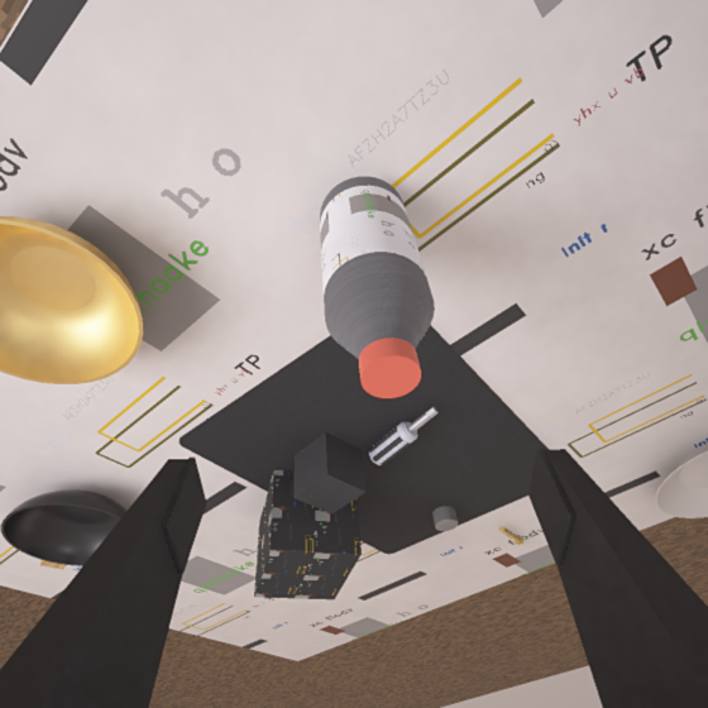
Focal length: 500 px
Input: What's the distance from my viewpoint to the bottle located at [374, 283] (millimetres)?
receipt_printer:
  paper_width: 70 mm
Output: 262 mm
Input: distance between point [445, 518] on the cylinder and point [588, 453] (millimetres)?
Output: 191 mm
